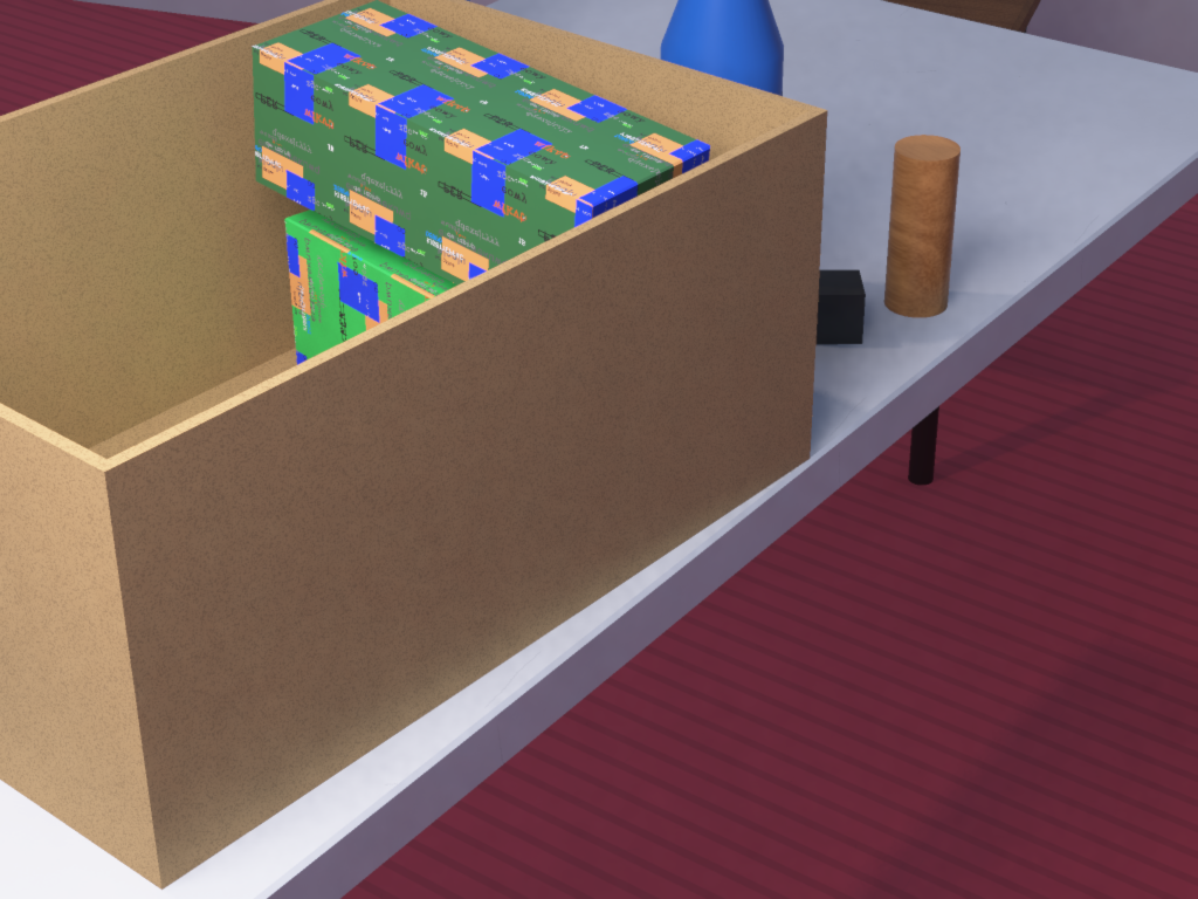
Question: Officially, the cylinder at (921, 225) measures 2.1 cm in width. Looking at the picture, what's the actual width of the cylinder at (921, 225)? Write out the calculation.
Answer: Actual size ≈ 2.1 cm, as given
There's nothing to calculate: the width is 2.1 cm.
